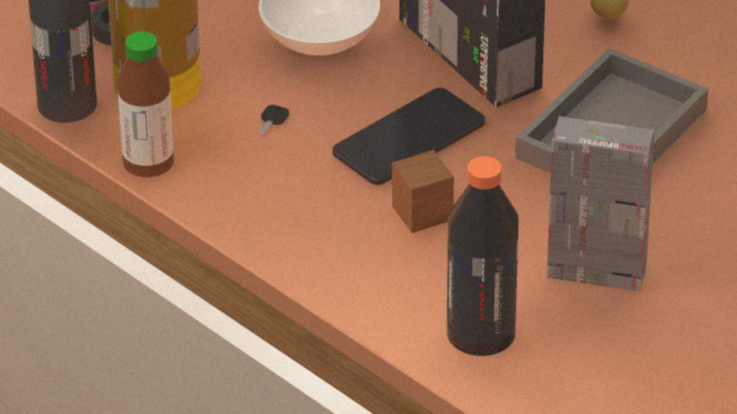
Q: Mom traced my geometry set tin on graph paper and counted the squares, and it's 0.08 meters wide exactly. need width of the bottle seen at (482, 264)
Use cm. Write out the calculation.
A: Depth ≈ 312.7 cm
Edges: (447, 255), (517, 256)
Span in pixels = √((517 − 447)² + (256 − 255)²) = 70 px
Focal length ≈ 3480 px
Physical span = depth × span in pixels ÷ focal length = 312.7 × 70 ÷ 3480 = 6.3 cm
